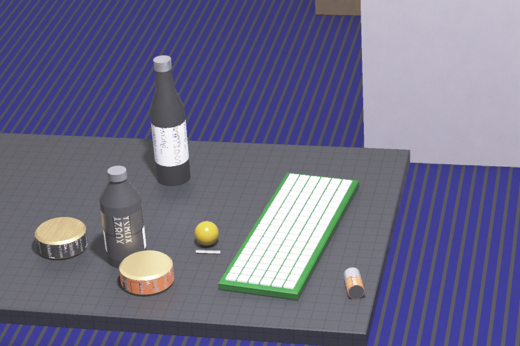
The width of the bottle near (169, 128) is 0.06 m.
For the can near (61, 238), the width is 0.08 m.
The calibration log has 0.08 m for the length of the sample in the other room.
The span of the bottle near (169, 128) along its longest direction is 0.24 m.
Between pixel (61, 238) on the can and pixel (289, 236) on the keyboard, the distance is 0.37 m.
